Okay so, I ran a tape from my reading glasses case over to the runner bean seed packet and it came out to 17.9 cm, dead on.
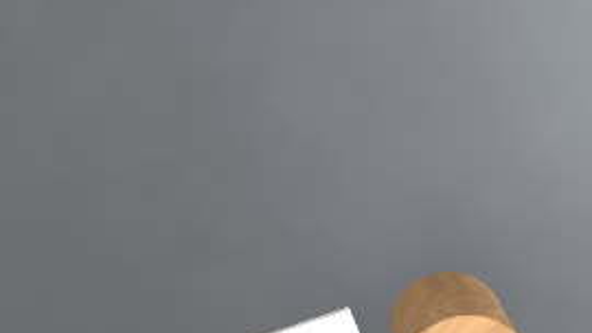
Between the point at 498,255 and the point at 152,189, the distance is 12.4 cm.
